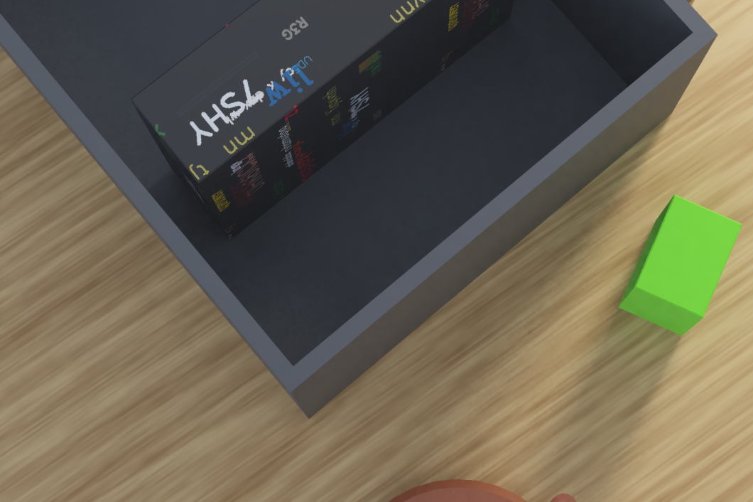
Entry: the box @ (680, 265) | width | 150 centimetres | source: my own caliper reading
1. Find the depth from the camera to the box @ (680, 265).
100.4 centimetres.
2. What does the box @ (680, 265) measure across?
I think there's been a mix-up: it looks like 4.8 centimetres, not 150 centimetres.
